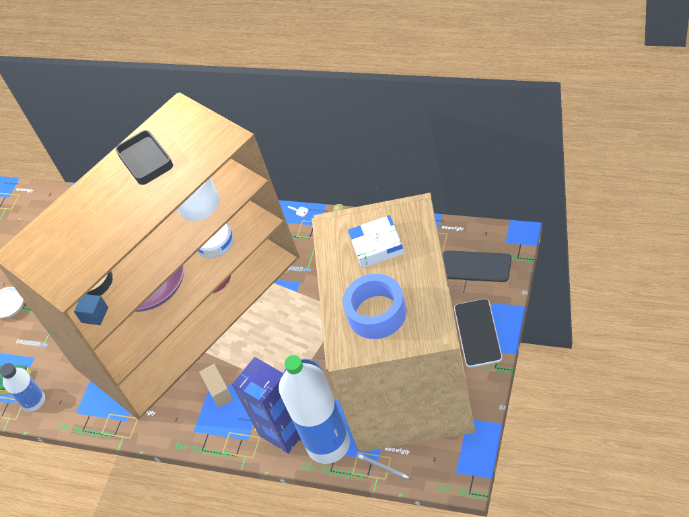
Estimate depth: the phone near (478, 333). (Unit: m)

I'd say 2.25 metres.

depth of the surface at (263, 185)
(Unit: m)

About 2.24 metres from the camera.

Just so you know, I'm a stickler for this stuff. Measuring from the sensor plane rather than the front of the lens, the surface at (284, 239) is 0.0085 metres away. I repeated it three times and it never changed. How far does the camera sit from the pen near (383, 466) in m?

I'd estimate 2.11 metres.

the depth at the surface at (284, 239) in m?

0.0085 metres can't be right. It looks like about 2.43 metres.

